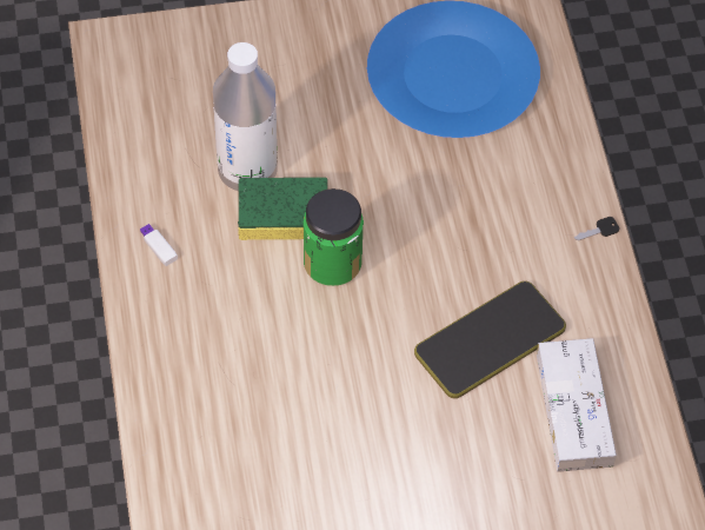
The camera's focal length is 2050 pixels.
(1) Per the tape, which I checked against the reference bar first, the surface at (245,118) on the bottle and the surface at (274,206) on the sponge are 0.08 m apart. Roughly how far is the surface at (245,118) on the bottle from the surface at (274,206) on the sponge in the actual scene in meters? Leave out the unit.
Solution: 0.08
